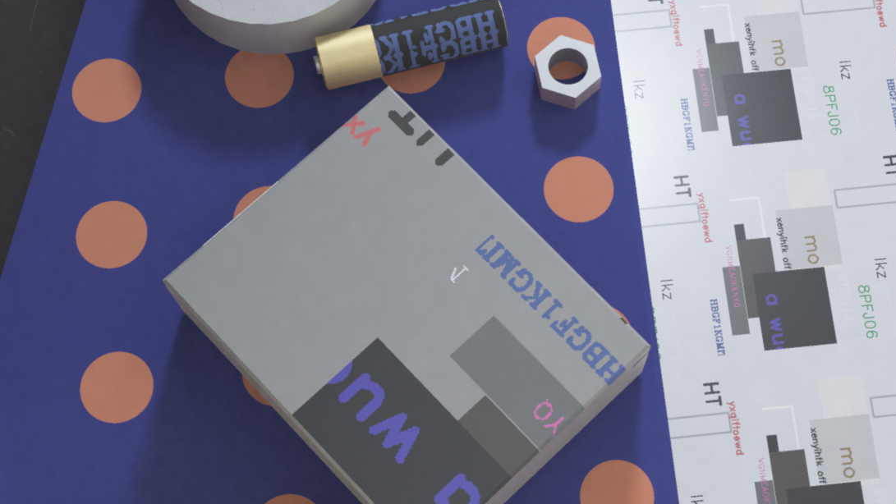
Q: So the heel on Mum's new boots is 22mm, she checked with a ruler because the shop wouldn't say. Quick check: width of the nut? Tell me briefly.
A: The nut has a width of 17mm.
